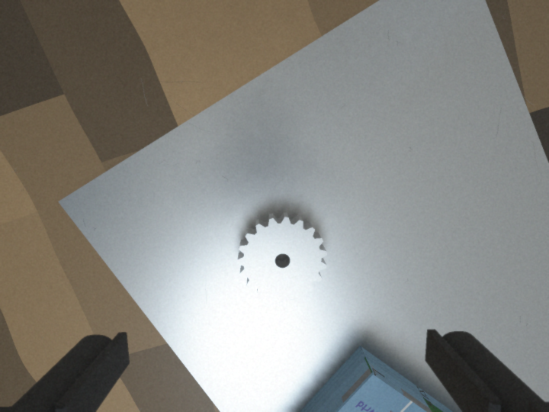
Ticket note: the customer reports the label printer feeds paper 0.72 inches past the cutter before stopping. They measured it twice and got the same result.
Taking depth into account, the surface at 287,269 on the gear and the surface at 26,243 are 6.4 inches apart.
